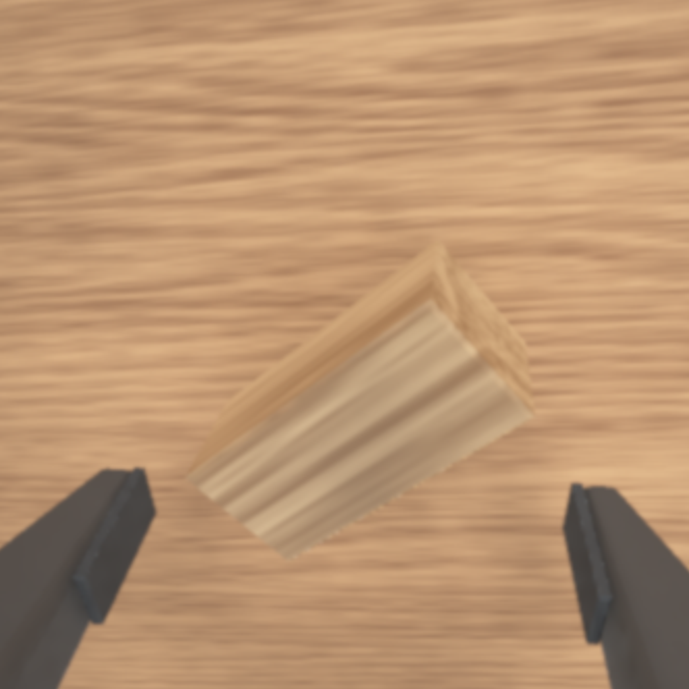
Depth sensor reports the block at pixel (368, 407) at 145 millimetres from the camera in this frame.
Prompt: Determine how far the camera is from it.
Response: 145 millimetres

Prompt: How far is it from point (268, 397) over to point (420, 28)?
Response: 89 millimetres

